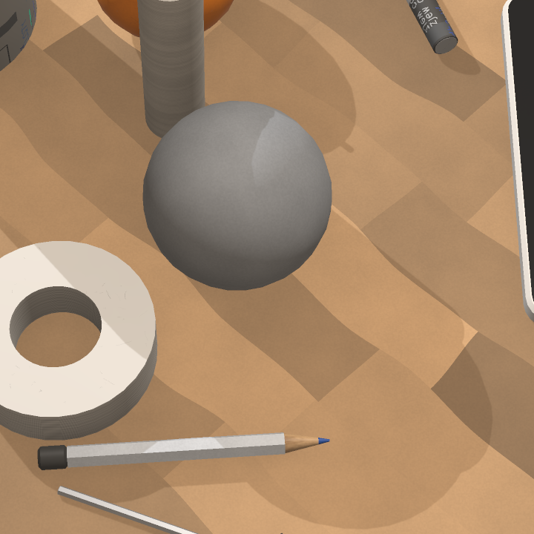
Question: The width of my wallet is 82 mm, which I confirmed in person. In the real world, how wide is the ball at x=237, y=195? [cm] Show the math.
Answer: Depth ≈ 55.7 cm
Edges: (170, 263), (303, 130)
Apparent size = √((303 − 170)² + (263 − 130)²) = 188 px
Focal length ≈ 1610 px
Real size = depth × apparent size ÷ focal length = 55.7 × 188 ÷ 1610 = 6.5 cm
